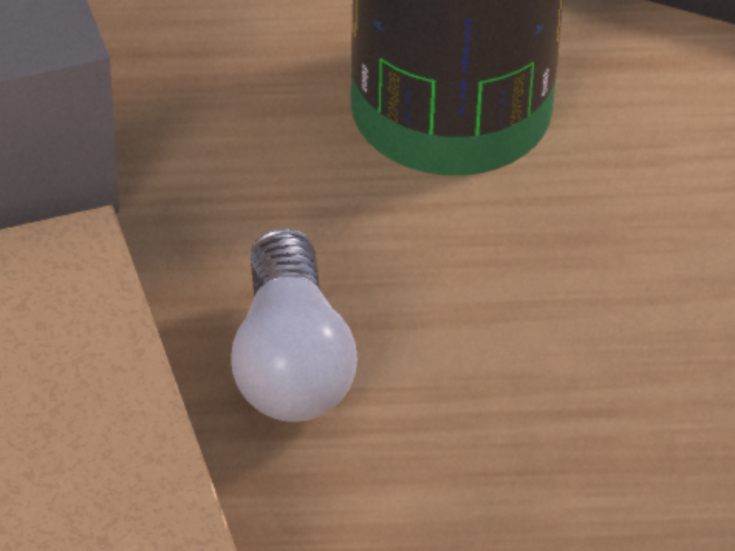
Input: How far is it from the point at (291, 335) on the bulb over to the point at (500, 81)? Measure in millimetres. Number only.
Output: 99
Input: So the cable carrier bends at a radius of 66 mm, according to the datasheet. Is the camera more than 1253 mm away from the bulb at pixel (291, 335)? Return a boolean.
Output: False
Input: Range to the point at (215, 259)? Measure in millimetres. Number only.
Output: 790
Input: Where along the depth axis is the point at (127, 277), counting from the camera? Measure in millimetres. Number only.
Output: 745
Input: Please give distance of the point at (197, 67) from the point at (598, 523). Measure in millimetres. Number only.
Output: 186
